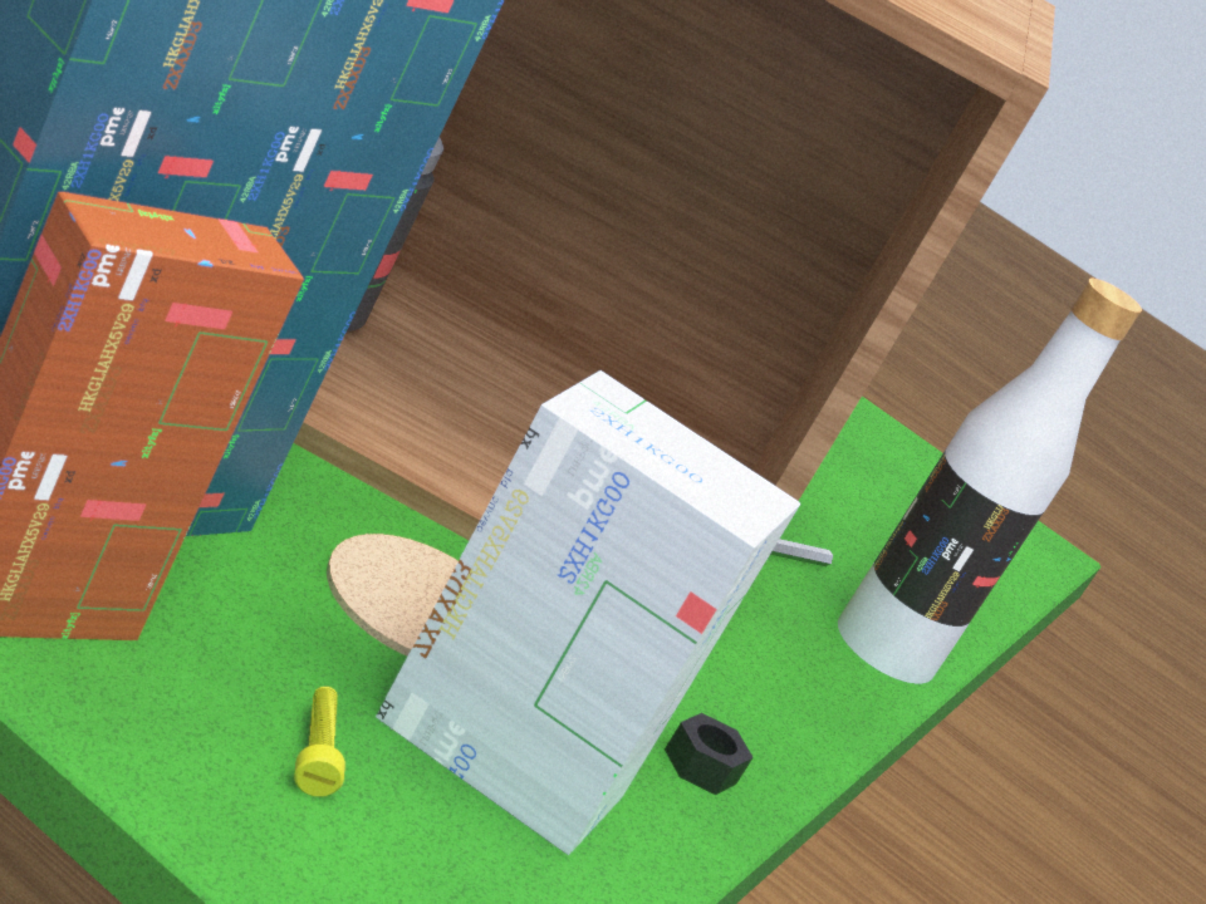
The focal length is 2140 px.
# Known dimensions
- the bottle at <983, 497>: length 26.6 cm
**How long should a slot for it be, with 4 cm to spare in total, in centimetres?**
30.6 cm.

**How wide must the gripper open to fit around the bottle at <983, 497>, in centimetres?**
6.6 cm.

